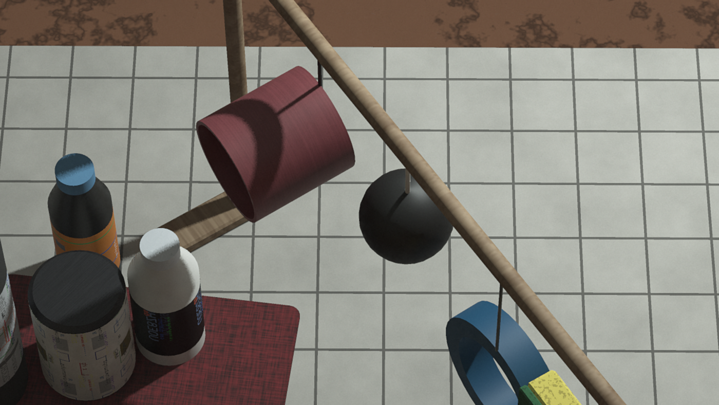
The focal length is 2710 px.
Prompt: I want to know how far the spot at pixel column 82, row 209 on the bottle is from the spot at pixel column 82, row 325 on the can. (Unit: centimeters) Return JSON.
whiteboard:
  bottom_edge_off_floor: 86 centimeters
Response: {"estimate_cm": 10}

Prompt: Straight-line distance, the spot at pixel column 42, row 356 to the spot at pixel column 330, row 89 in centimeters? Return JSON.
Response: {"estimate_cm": 36}

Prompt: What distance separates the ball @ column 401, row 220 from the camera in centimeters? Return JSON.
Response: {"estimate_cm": 185}

